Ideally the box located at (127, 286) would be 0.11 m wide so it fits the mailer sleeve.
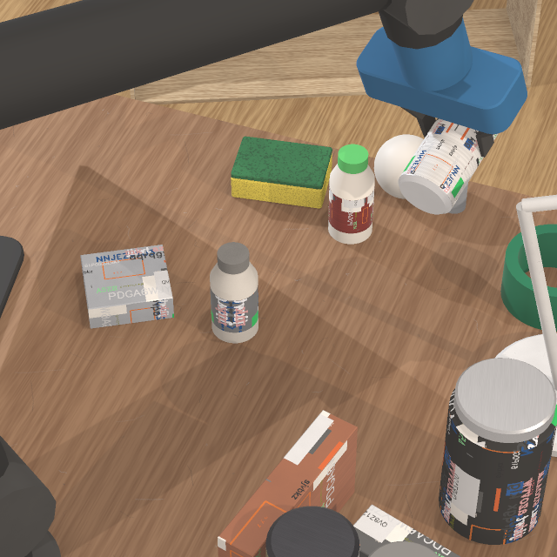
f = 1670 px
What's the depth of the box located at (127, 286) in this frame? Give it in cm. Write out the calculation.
Real size ~ 8.2 cm
Edge pixels: (85, 291), (169, 280)
Apparent size = sqrt((169 - 85)**2 + (291 - 280)**2) = 85 px
Depth = focal length * real size / apparent size = 1670 * 8.2 / 85 = 161.1 cm
